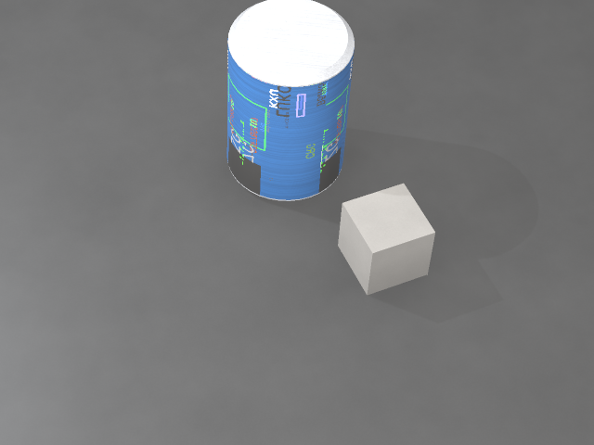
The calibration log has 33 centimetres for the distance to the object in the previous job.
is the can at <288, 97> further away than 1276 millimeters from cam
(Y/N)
N
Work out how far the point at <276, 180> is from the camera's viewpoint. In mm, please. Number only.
884
